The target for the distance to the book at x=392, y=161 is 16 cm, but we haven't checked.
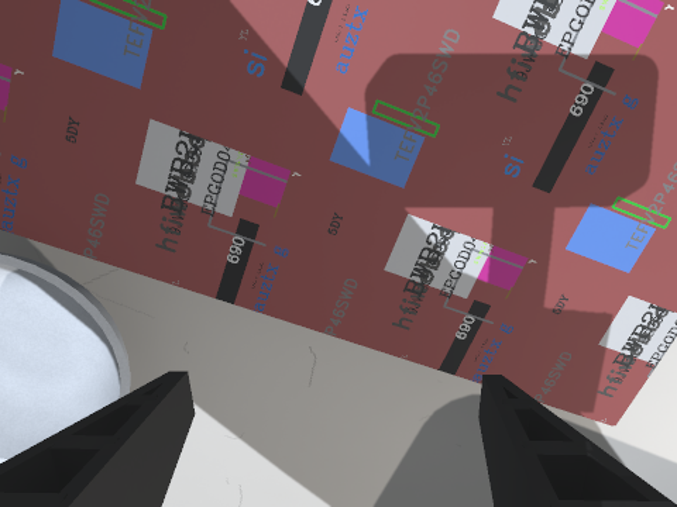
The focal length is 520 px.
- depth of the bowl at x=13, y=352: 19 cm
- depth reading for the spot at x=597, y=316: 17 cm
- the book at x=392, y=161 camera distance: 15 cm
